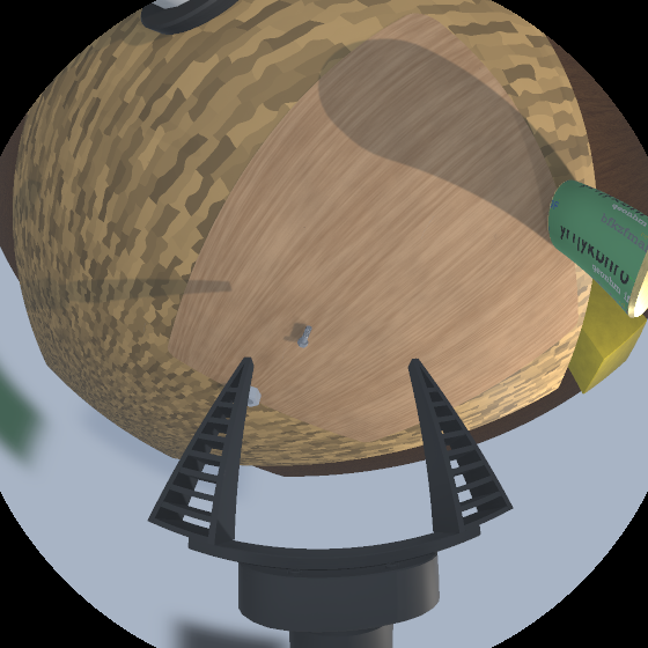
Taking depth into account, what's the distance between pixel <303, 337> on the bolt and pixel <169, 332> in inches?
7 inches
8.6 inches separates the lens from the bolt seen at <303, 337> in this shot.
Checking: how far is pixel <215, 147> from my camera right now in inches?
4.4 inches
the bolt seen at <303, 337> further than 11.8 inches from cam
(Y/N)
N
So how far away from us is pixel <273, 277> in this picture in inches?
7.3 inches
